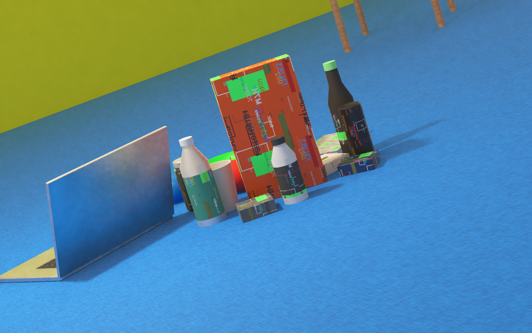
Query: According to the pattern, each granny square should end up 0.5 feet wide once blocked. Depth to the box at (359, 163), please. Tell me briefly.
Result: I'd say 8.2 feet.
